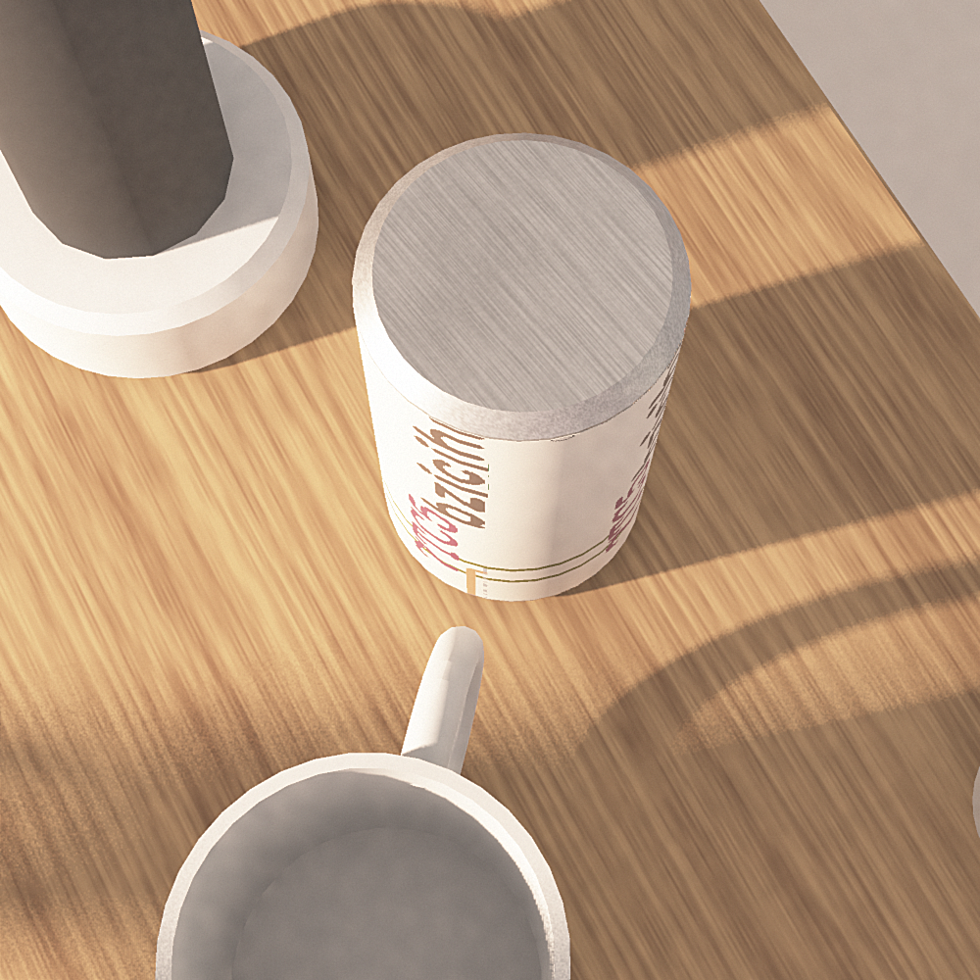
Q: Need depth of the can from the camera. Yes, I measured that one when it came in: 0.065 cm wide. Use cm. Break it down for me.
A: 0.065 cm can't be right, so I'll go by the picture.
Real span ≈ 6.5 cm
Edge pixels: (356, 324), (665, 405)
Span in pixels = √((665 - 356)² + (405 - 324)²) = 319 px
Focal length ≈ 1740 px
Depth = focal length × real span / span in pixels = 1740 × 6.5 / 319 = 35.5 cm
